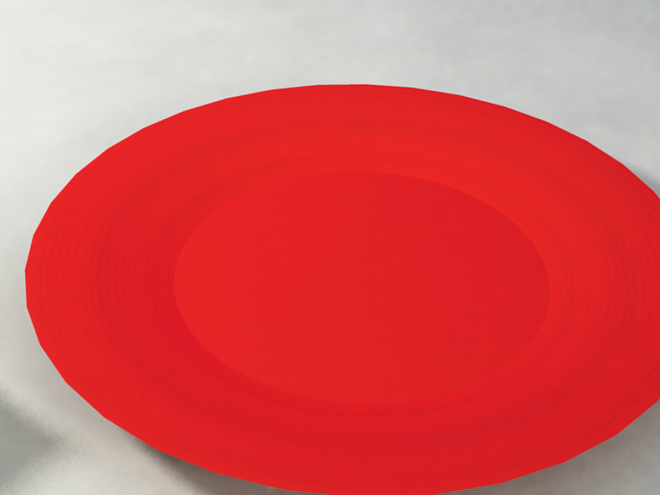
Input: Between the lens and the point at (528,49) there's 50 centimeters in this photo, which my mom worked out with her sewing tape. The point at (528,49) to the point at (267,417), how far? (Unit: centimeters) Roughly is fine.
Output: About 25 centimeters.
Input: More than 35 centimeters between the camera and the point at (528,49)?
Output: Yes.
